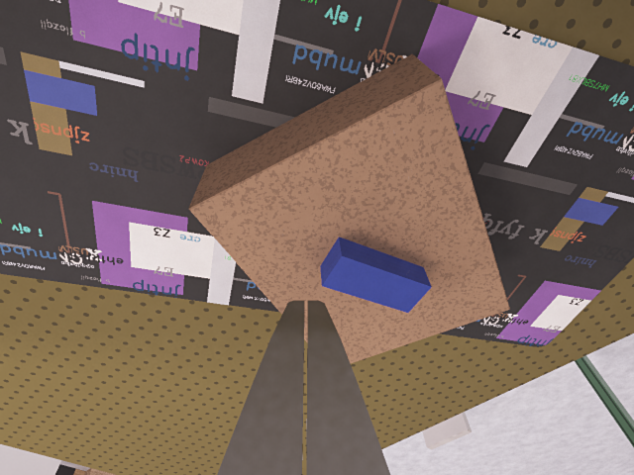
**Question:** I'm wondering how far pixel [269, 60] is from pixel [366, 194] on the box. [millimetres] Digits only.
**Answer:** 97

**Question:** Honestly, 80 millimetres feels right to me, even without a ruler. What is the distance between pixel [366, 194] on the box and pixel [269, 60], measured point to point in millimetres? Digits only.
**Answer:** 97

